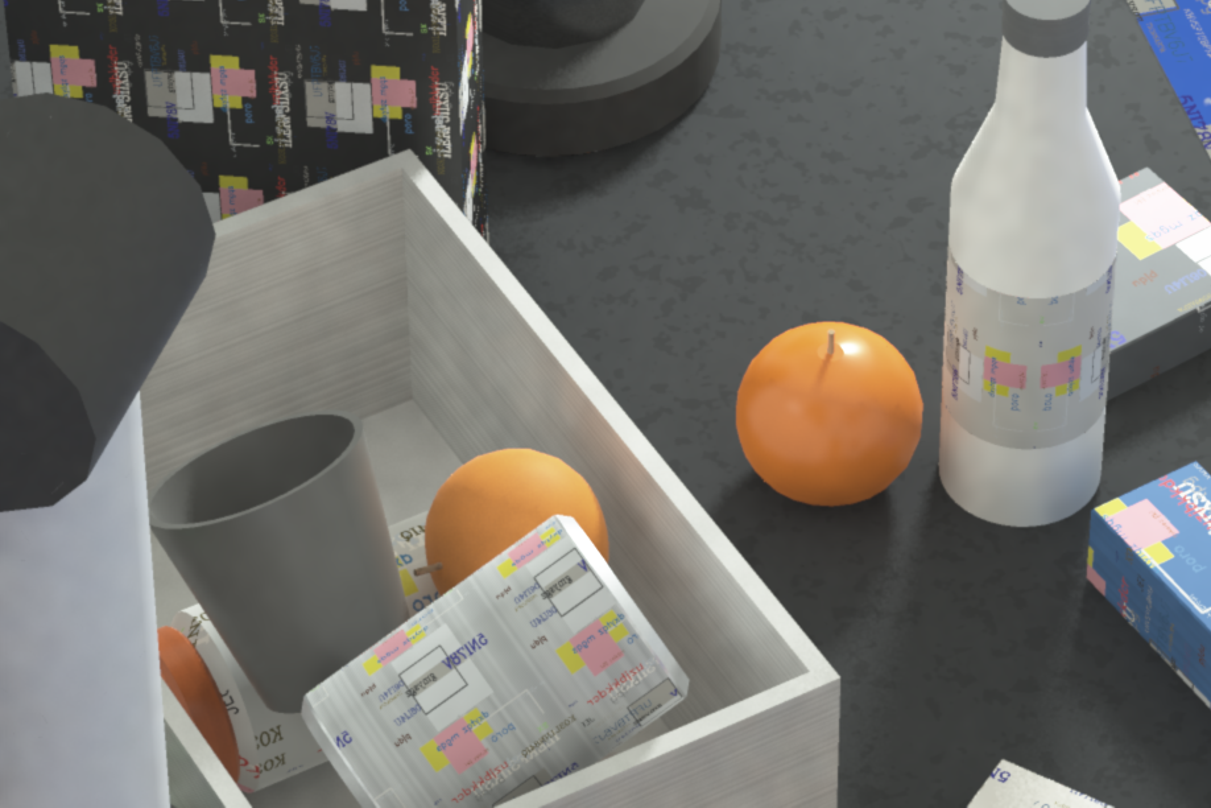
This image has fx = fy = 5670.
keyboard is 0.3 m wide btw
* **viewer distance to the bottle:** 1.99 m.
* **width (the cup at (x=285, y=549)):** 0.07 m.
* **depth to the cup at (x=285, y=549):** 1.86 m.
